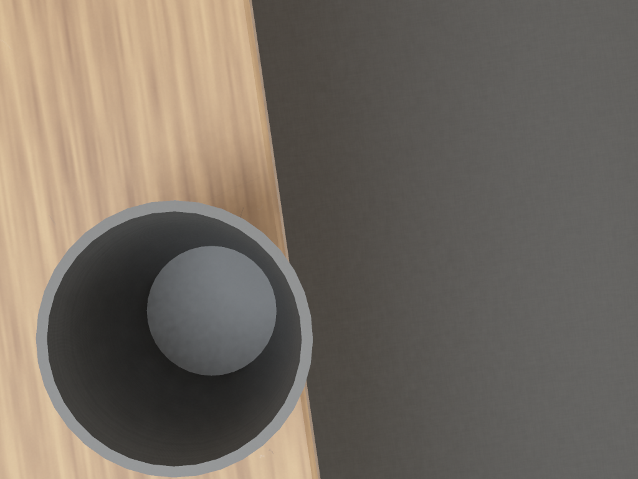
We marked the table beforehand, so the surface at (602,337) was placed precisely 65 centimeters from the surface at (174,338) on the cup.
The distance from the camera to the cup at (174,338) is 35.7 centimeters.
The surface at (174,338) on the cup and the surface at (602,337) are 65 centimeters apart.
